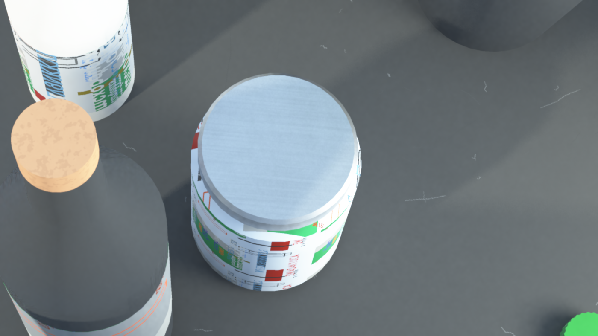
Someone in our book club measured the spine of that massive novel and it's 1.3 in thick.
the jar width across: 3.2 in.
